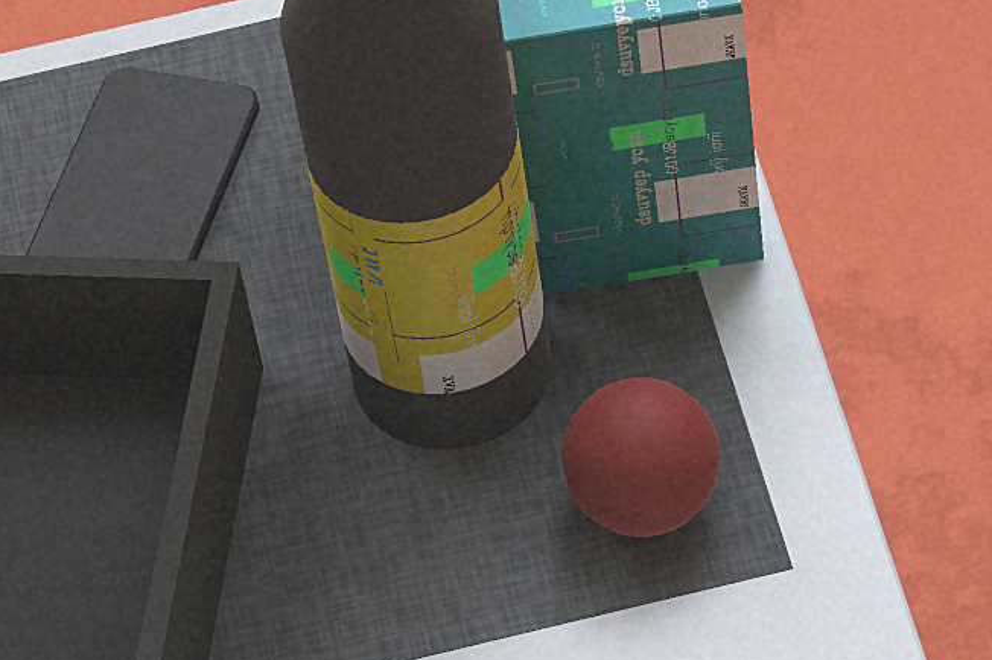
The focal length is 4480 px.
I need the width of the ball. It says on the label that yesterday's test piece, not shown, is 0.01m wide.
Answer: 0.07m
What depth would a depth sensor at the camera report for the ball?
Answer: 1.85m
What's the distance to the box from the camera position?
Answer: 1.9m
